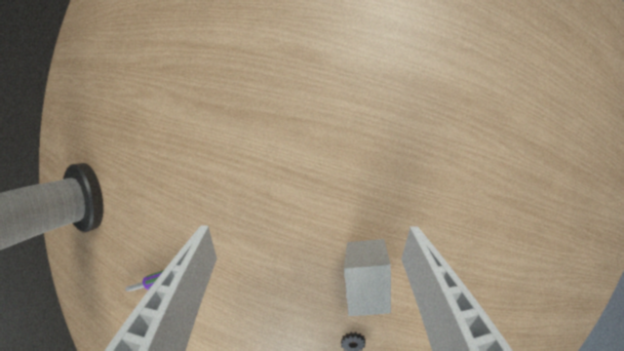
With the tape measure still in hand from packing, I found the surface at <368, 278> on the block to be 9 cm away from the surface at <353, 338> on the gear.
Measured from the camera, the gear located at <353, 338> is 19 cm away.
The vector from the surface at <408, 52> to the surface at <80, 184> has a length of 35 cm.
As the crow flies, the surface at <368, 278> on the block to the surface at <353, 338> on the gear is 9 cm.
